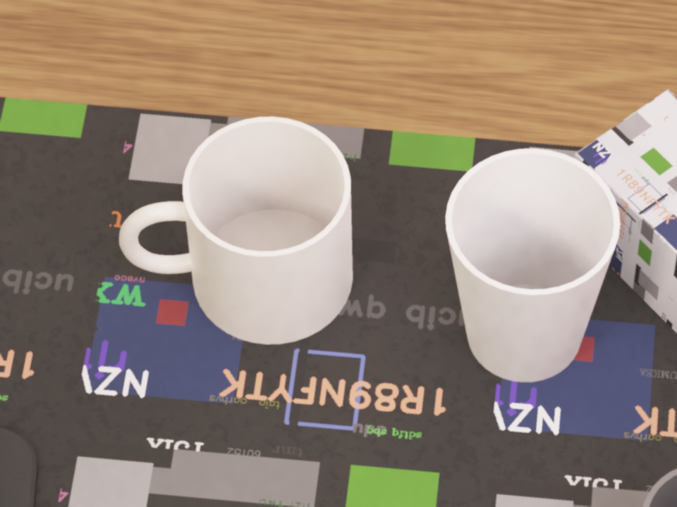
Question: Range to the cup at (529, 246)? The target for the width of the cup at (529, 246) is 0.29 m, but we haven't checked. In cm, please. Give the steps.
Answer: Physical size ≈ 8.4 cm
Opposite edges: (447, 235), (600, 289)
Size in pixels = √((600 − 447)² + (289 − 235)²) = 162 px
Focal length ≈ 2880 px
Distance = focal length × physical size ÷ size in pixels = 2880 × 8.4 ÷ 162 = 149.3 cm
